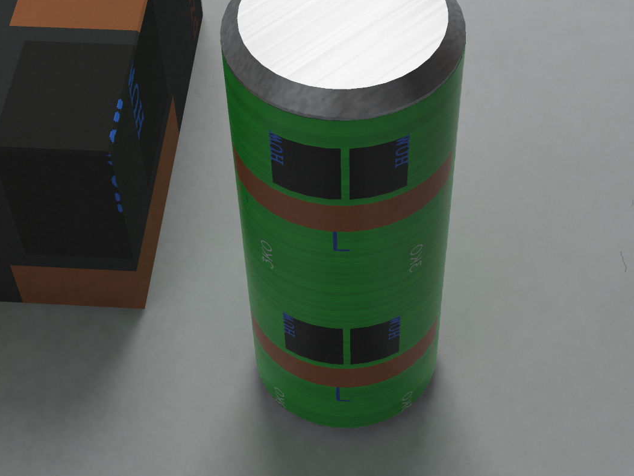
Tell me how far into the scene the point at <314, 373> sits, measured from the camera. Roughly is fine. about 13 inches
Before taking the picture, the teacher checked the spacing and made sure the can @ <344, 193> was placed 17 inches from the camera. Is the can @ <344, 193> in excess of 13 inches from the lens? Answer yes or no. yes
